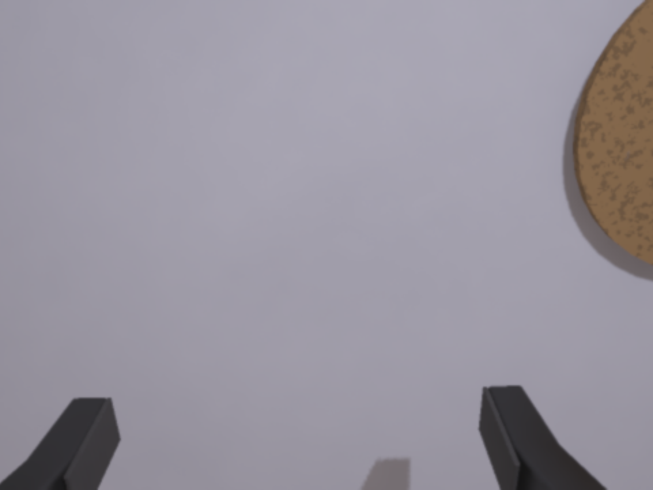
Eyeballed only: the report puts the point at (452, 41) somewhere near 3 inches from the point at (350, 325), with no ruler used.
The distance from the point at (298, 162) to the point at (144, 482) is 5 inches.
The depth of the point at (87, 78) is 6 inches.
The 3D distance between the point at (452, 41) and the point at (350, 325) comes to 4 inches.
